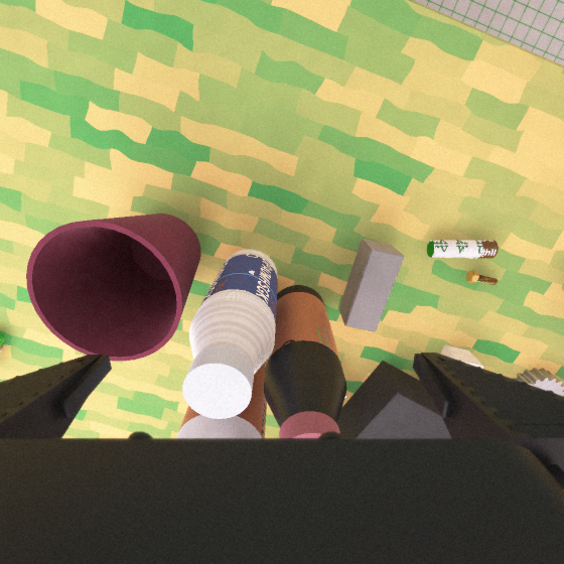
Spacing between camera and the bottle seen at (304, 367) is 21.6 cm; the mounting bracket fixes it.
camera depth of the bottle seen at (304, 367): 21.6 cm.
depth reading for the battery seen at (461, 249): 31.1 cm.
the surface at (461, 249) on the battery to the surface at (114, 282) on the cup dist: 32.8 cm.
